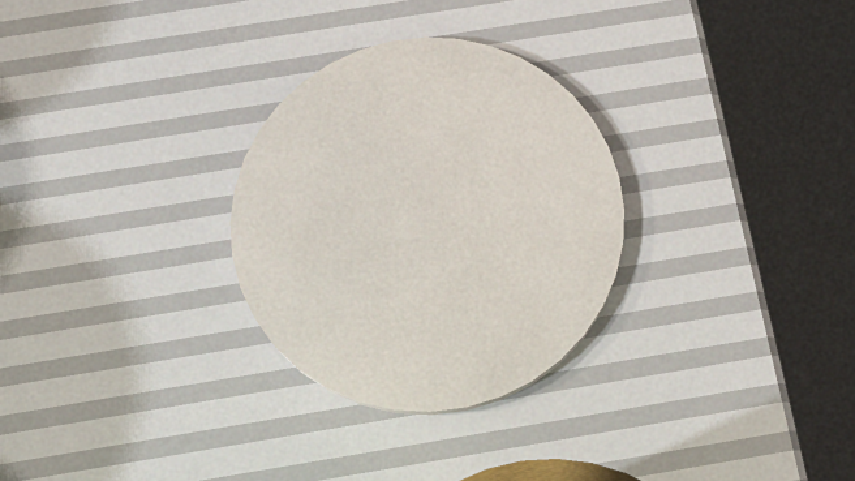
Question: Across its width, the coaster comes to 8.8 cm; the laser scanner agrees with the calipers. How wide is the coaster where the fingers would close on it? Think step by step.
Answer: Actual size = 8.8 cm (your figure)
Answer: 8.8 cm
